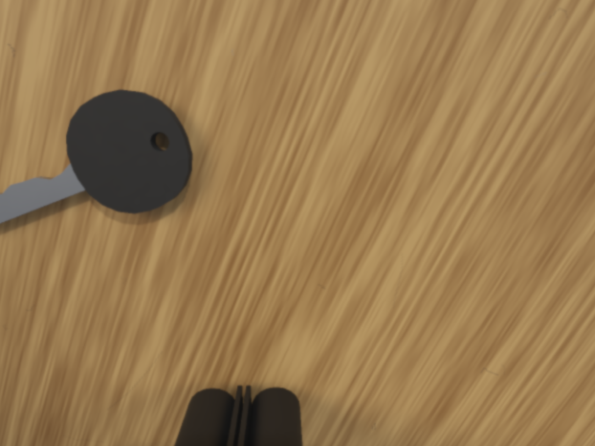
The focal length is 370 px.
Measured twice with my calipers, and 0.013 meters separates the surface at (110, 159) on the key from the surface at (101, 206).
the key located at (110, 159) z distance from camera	0.081 meters
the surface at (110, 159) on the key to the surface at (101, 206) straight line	0.013 meters
